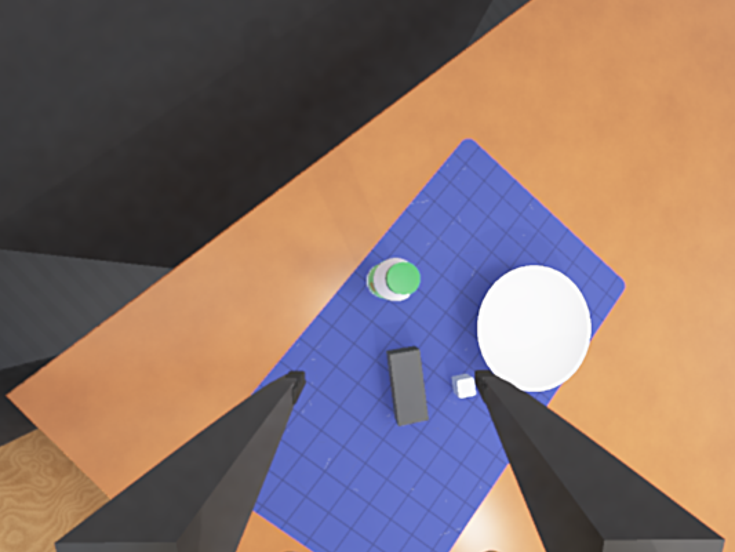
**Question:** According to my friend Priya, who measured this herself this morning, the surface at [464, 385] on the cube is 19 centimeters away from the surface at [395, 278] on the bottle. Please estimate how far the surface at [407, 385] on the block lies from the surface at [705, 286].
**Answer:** About 48.4 centimeters.

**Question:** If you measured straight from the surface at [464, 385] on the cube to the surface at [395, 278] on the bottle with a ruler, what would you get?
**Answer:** 19 centimeters.

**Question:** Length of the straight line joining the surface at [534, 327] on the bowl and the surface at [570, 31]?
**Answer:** About 42.8 centimeters.

